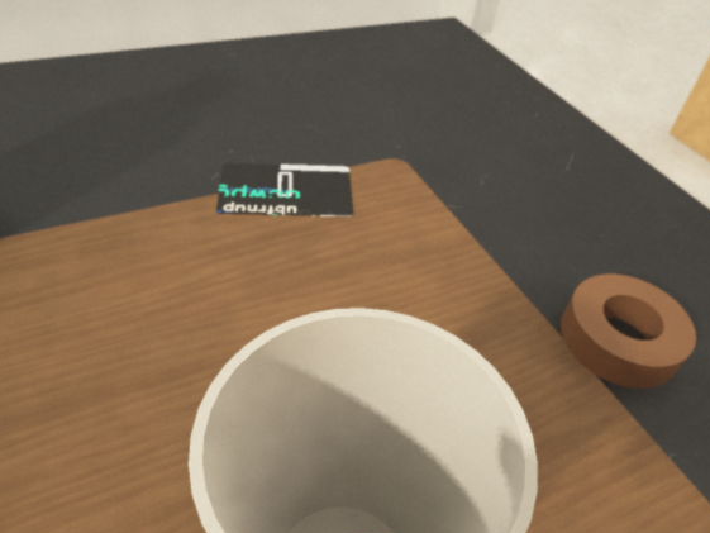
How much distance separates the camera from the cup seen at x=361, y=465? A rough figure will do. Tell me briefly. Somewhere near 0.21 meters.
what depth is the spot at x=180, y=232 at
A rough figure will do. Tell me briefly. Around 0.35 meters.
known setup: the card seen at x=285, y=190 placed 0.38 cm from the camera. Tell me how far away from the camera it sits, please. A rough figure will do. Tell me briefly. That 0.38 cm doesn't fit this picture. I'd estimate 0.38 meters.
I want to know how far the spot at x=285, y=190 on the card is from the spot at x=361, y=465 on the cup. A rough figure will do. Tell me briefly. Roughly 0.22 meters.
